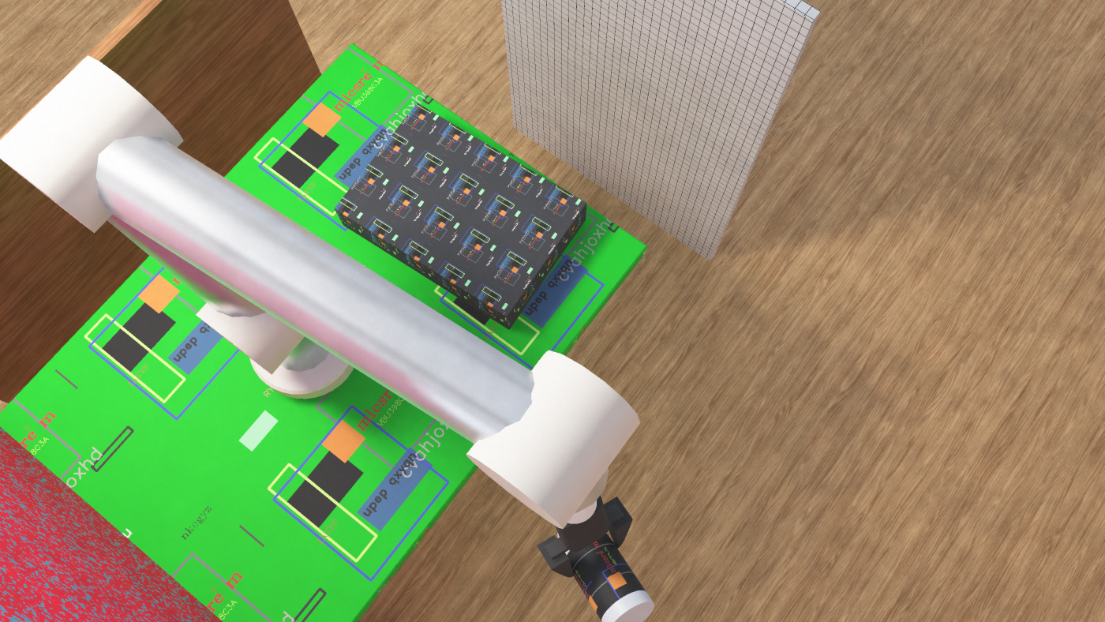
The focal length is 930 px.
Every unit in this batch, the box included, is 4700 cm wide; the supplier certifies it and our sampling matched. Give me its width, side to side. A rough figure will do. 4700 cm can't be right. It looks like about 20 cm.
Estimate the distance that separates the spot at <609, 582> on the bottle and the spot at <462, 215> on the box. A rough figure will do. 53 cm
